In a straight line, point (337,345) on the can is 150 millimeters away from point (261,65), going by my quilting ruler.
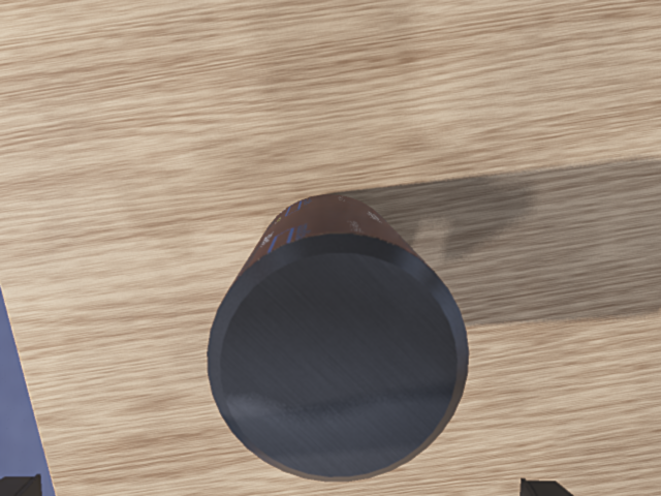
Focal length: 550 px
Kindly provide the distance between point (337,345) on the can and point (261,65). 150 millimeters
